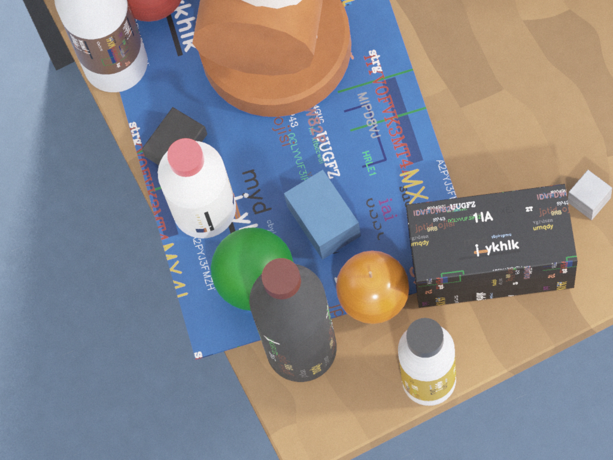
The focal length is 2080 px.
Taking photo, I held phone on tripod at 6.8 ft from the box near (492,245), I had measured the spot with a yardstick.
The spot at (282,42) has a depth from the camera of 6.8 ft.
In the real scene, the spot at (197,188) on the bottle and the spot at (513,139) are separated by 1.2 ft, point to point.
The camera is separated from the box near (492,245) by 6.8 ft.
